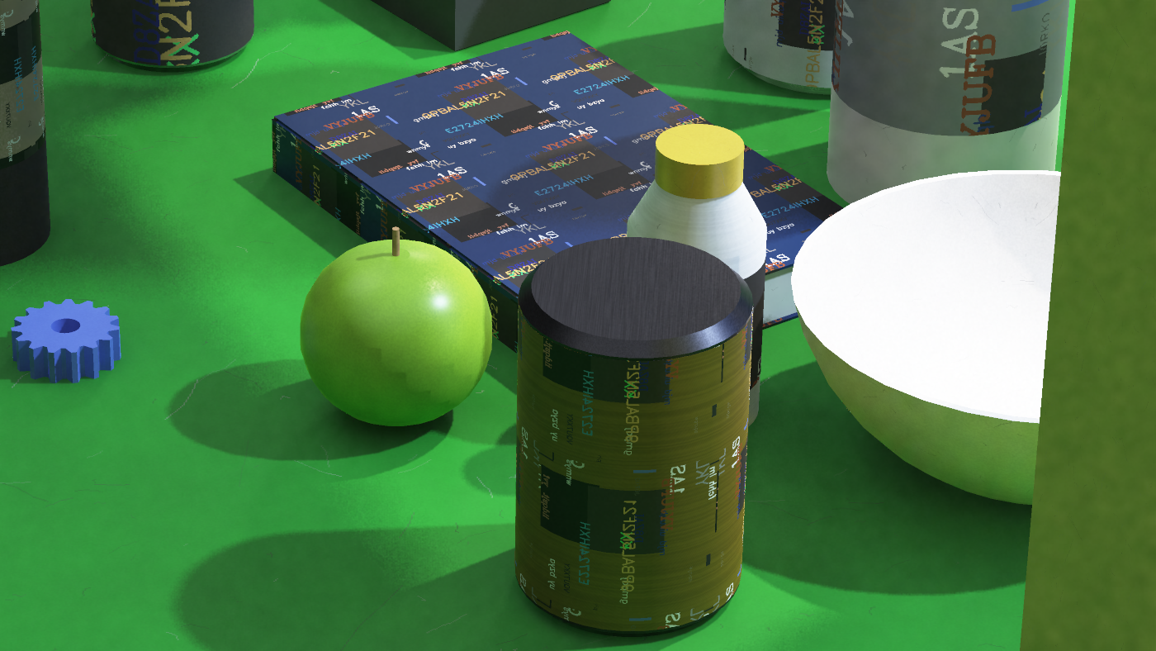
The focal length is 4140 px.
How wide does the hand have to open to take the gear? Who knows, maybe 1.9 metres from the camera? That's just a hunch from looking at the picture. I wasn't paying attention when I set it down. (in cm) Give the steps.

Depth ≈ 145.9 cm
Edges: (12, 341), (120, 341)
Size in pixels = 120 - 12 = 108 px
Real size = depth * size in pixels / focal length = 145.9 * 108 / 4140 = 3.8 cm
